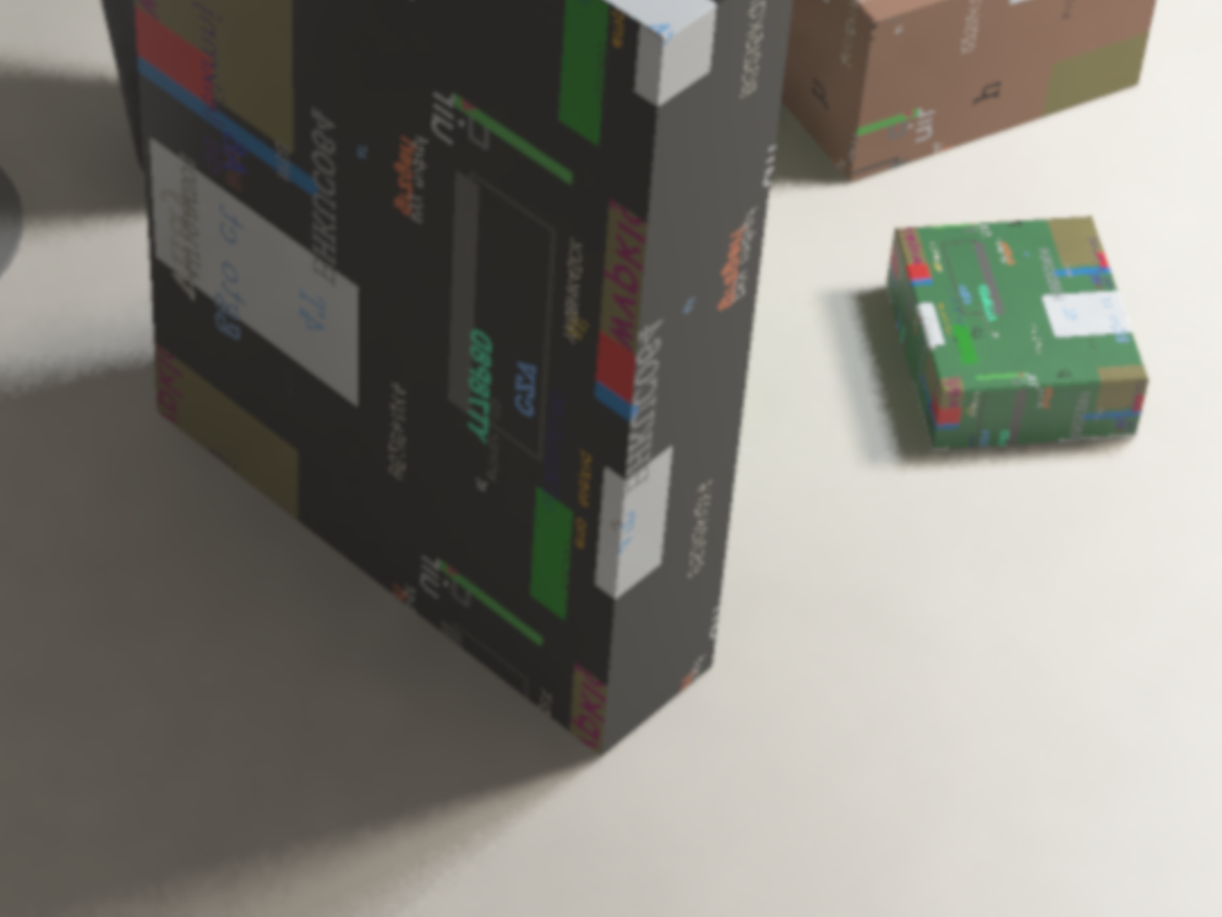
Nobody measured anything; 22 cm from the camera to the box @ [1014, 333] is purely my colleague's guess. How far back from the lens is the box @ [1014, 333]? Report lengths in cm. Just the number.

119.2

